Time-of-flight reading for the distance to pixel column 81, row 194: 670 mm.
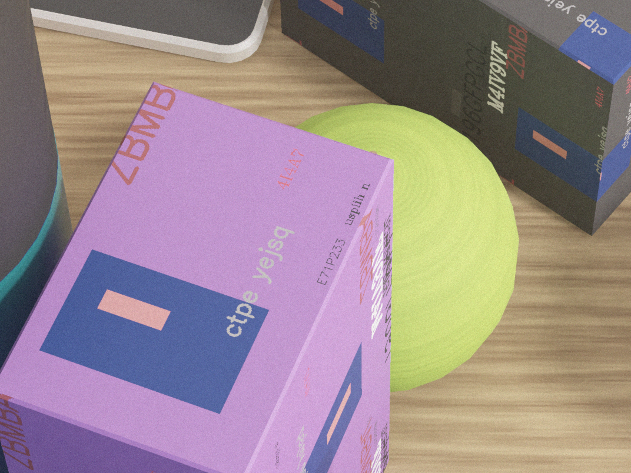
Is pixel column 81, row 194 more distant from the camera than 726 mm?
no
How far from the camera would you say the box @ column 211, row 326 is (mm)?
491
